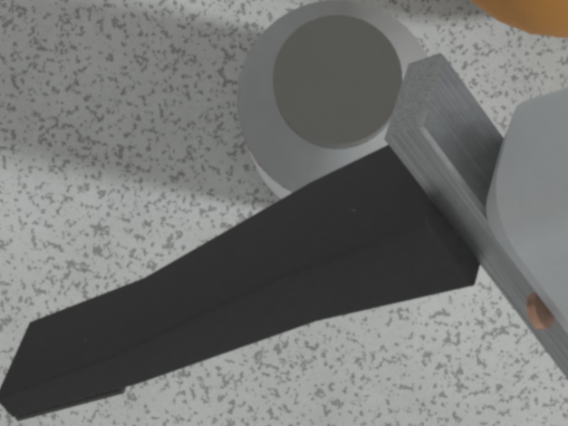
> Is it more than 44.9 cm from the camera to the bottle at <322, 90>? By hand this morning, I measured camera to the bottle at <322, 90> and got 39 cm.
no
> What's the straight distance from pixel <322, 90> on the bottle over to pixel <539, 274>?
17.9 cm
